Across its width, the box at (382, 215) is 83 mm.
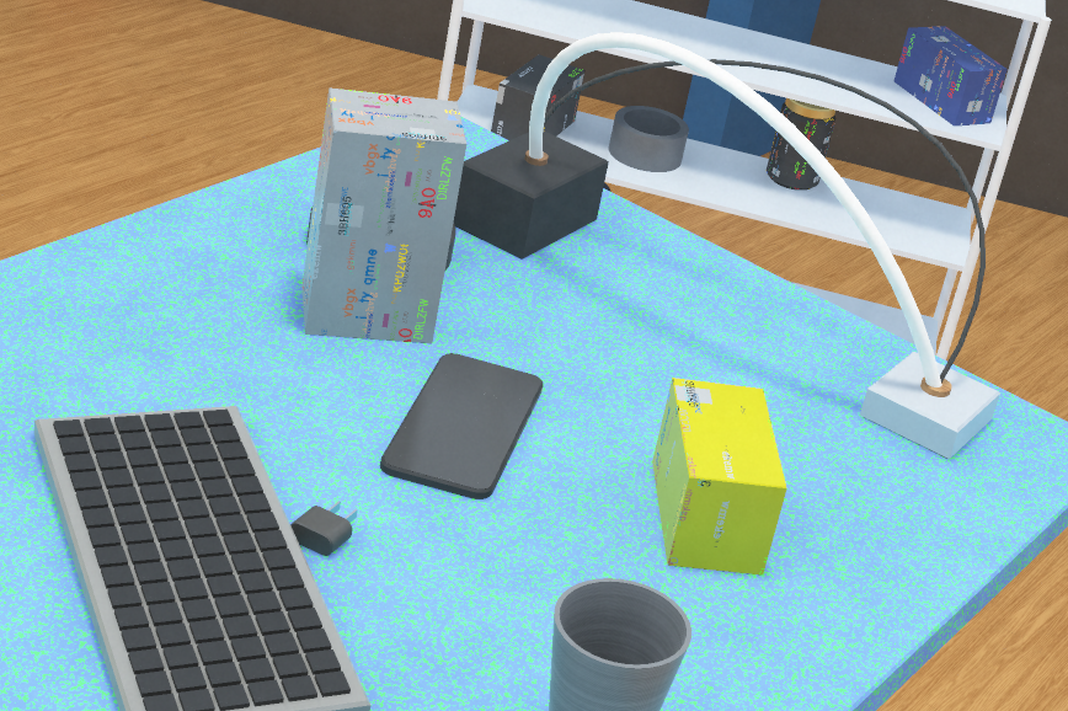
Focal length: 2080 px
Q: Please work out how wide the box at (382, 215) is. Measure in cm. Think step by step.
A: True size ≈ 8.3 cm, as given
No estimate is needed, so the answer is 8.3 cm.
